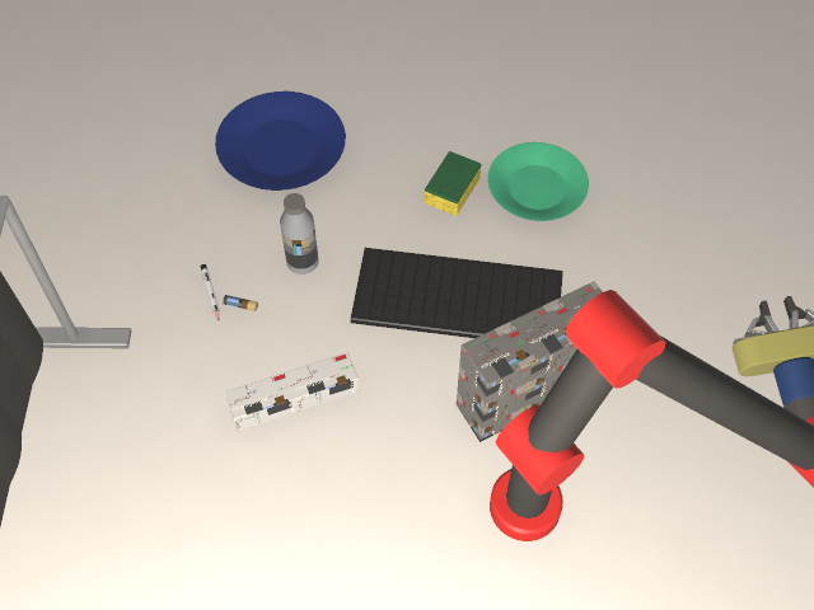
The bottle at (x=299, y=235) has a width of 5 cm.
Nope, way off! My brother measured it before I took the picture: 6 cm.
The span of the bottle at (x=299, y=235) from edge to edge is 6 cm.
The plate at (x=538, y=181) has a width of 21 cm.
